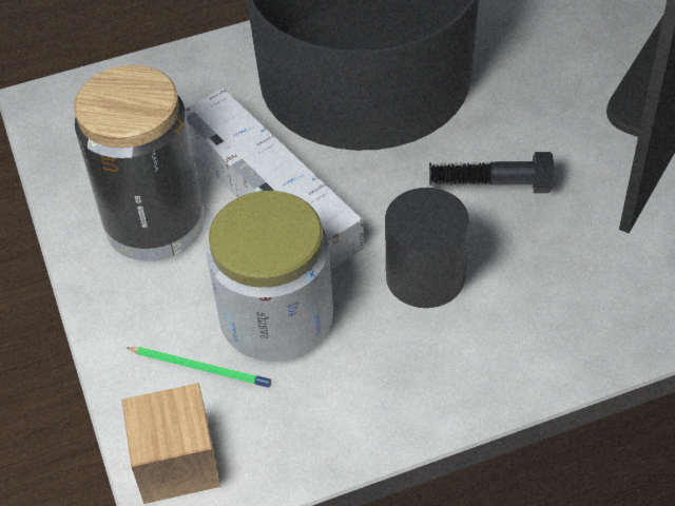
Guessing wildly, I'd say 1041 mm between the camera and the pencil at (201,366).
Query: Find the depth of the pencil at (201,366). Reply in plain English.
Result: Roughly 936 mm.
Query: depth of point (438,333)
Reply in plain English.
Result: The depth is 954 mm.
